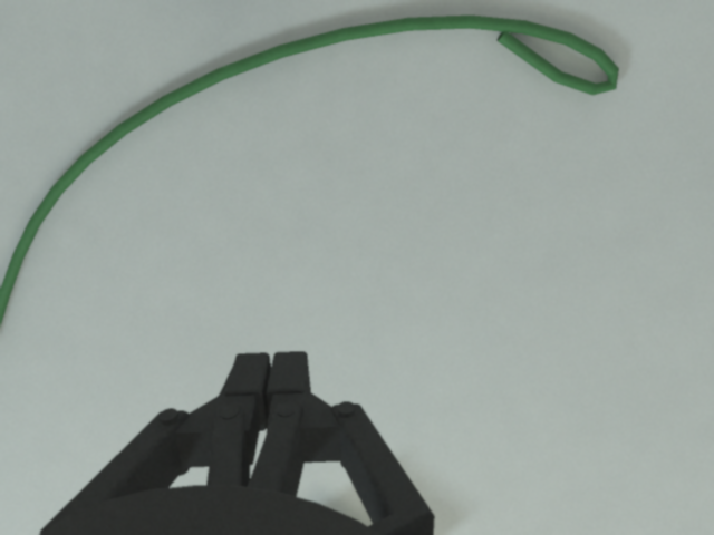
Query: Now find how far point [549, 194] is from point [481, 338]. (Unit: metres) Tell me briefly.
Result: About 0.076 m.
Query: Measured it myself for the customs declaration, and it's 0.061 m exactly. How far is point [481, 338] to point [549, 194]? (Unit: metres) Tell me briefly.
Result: 0.061 m, going by the figure you gave.
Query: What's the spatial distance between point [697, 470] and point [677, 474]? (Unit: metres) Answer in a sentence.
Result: I get 0.009 m.
